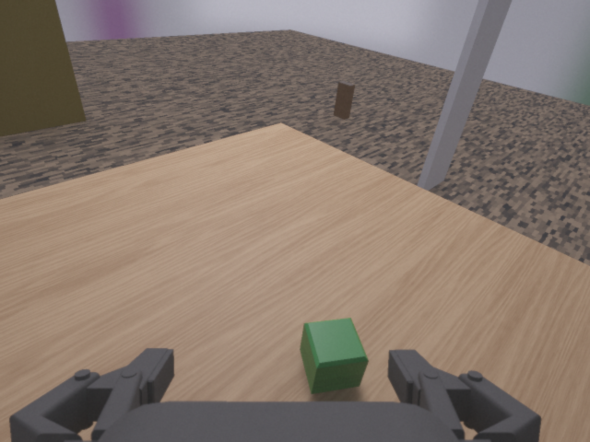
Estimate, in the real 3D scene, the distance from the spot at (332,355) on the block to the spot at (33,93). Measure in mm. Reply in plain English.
2362 millimetres
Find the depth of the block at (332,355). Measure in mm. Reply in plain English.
The camera is 150 millimetres from the block at (332,355).
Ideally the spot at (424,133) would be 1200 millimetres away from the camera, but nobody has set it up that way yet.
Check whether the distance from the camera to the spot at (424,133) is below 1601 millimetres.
no
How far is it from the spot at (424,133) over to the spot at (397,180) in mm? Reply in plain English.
It's about 2368 millimetres.
